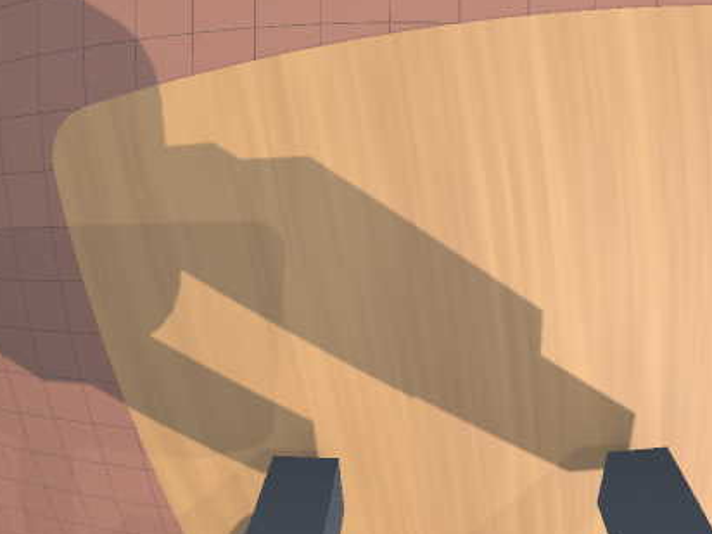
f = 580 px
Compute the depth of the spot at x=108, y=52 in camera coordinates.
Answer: approximately 4 inches
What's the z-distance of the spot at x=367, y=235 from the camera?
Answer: approximately 4.2 inches
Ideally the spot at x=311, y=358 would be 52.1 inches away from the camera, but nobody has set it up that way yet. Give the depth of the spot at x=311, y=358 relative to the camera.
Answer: approximately 4.5 inches
